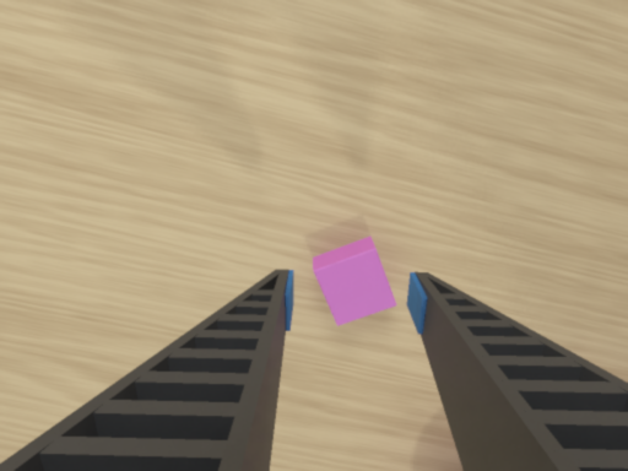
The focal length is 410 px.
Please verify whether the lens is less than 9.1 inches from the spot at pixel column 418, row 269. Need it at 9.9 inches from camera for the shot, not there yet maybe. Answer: yes
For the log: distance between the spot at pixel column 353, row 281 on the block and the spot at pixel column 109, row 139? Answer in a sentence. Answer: They're about 4.1 inches apart.
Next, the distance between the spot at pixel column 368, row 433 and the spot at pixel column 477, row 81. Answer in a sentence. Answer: My estimate is 6.4 inches.
